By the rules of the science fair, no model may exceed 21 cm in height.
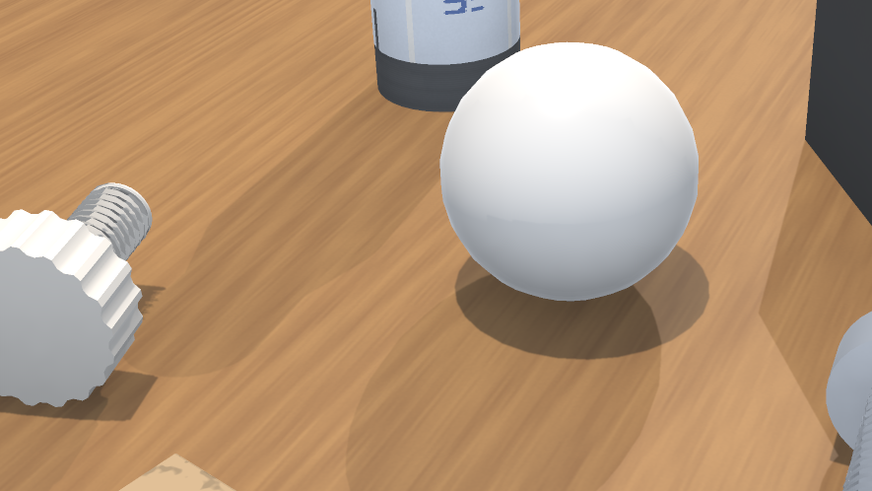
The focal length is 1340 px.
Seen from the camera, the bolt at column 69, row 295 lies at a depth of 25.9 cm.
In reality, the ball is 5.4 cm wide.
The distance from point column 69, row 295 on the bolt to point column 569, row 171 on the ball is 10 cm.
